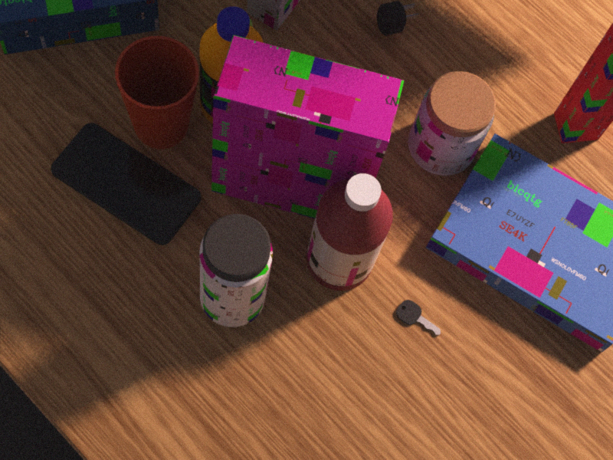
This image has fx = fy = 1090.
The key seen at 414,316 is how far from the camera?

1080 mm

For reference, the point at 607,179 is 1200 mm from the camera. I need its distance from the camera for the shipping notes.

1200 mm

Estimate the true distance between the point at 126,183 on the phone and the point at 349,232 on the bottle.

271 mm

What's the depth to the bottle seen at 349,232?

998 mm

